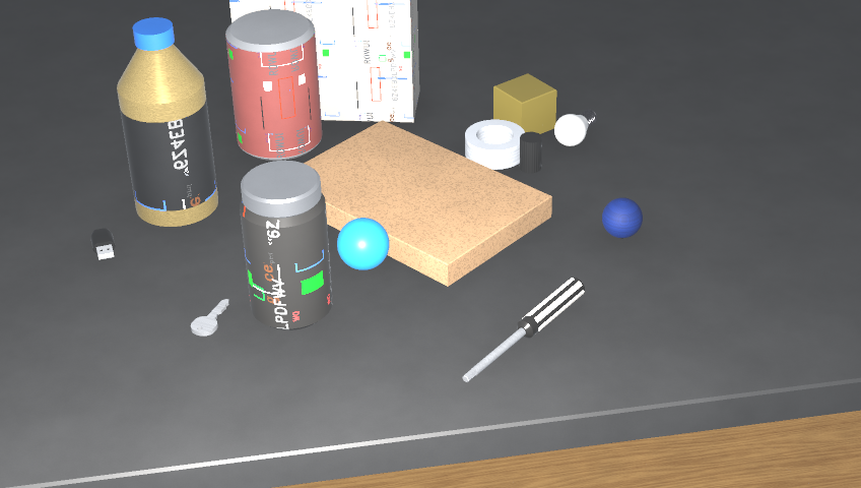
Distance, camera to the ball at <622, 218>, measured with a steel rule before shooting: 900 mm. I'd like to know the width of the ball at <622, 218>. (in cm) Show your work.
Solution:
Depth ≈ 90.0 cm (given)
Edge pixels: (602, 217), (642, 217)
Size in the image = 642 − 602 = 40 px
Focal length ≈ 1480 px
Real size = depth × size in the image ÷ focal length = 90.0 × 40 ÷ 1480 = 2.4 cm
